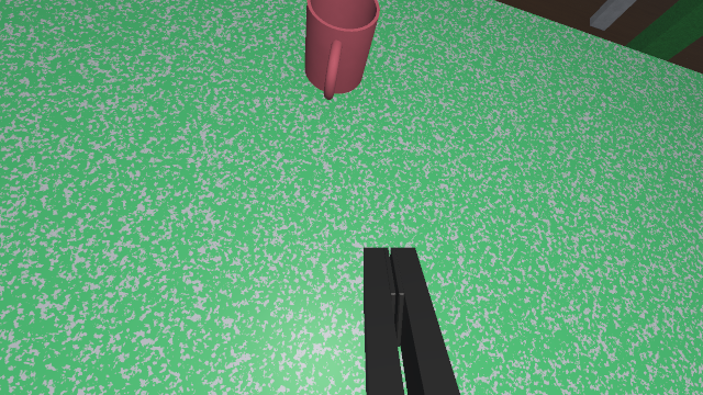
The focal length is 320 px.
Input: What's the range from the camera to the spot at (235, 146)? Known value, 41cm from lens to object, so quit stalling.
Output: 41cm
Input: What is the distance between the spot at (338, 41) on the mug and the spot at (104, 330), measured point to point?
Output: 39.8cm
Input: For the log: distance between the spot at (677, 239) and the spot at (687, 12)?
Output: 190.7cm
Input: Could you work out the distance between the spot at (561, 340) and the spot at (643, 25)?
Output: 359.8cm
